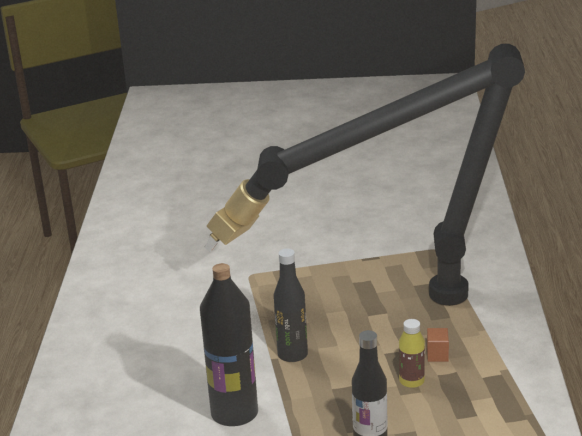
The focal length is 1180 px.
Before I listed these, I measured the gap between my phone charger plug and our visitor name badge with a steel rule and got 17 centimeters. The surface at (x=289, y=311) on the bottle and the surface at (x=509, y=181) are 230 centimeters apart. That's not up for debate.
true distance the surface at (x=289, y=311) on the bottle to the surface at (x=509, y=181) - 230 centimeters
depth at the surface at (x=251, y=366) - 208 centimeters
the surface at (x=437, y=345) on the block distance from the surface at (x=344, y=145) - 42 centimeters
